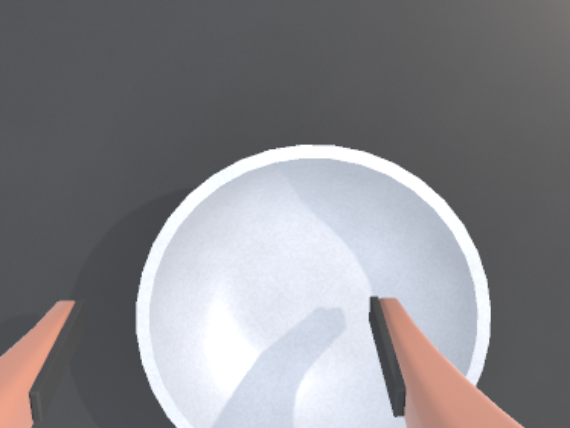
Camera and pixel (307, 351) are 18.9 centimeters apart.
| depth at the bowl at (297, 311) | 18.7 centimeters. |
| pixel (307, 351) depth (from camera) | 18.9 centimeters. |
